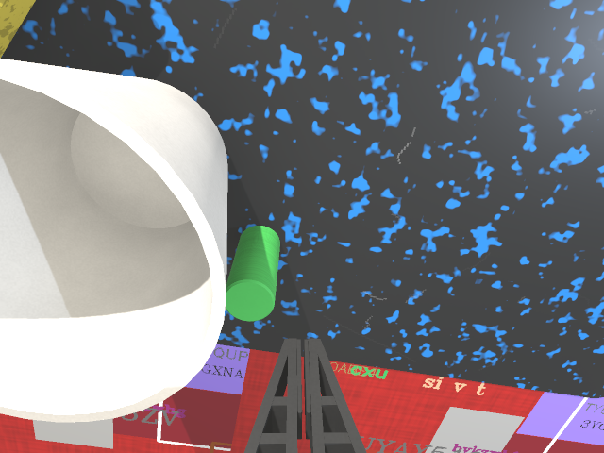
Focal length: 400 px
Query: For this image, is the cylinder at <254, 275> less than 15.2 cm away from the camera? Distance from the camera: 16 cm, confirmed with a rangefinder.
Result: No.
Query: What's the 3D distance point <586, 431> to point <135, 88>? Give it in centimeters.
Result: 34.4
